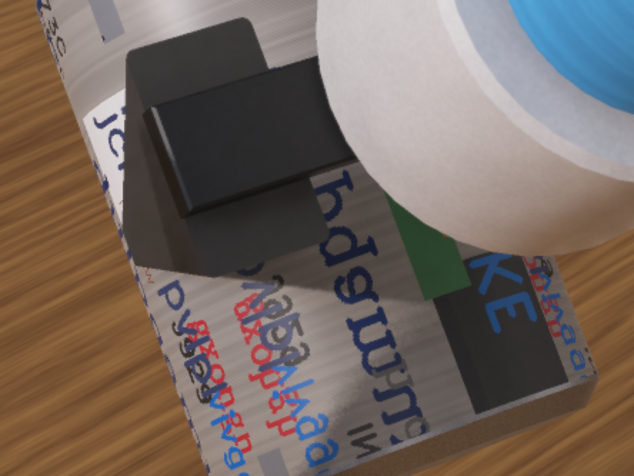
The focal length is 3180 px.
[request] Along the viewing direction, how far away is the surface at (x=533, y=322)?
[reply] 56.5 centimeters
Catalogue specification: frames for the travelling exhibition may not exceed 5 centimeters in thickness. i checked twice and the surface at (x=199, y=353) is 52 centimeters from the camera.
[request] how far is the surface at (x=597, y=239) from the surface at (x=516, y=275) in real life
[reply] 7.4 centimeters
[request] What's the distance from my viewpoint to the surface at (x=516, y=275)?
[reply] 51.7 centimeters
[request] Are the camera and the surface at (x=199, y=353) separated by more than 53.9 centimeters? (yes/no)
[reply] no
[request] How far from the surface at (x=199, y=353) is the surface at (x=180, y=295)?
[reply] 1 centimeter
